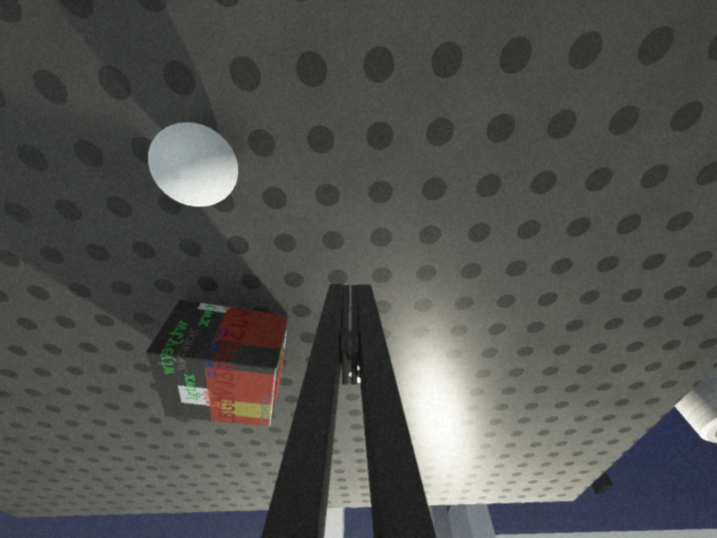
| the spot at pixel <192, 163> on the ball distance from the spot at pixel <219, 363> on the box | 130 mm |
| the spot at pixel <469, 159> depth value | 177 mm |
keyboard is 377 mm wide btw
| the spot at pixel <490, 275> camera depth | 228 mm |
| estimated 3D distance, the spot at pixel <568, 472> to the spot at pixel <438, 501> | 208 mm |
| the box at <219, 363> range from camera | 207 mm |
